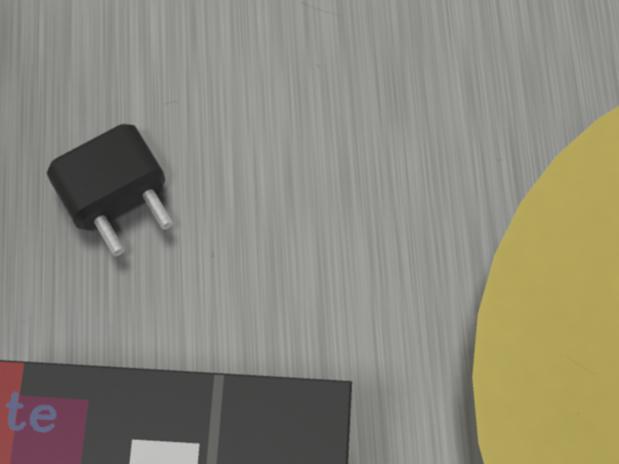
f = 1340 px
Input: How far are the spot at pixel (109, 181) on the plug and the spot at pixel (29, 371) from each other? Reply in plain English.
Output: From the spot at pixel (109, 181) on the plug to the spot at pixel (29, 371) it is 9.8 centimeters.
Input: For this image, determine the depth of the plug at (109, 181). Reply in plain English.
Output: The z-distance from the camera to the plug at (109, 181) is 45.9 centimeters.
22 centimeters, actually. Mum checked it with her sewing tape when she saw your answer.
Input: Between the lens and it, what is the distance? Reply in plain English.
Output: The depth at the plug at (109, 181) is 22 centimeters.
